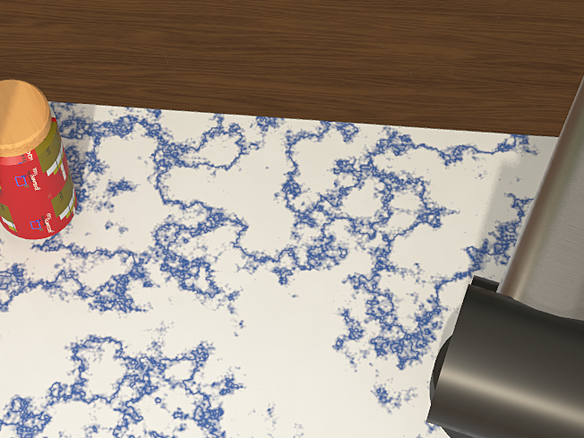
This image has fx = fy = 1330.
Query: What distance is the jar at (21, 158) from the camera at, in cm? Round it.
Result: 95 cm.
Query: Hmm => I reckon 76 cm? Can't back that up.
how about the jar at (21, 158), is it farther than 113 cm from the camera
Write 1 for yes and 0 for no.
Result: 0
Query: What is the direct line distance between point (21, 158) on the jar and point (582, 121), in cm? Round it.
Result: 40 cm.
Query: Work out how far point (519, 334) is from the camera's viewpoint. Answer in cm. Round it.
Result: 67 cm.
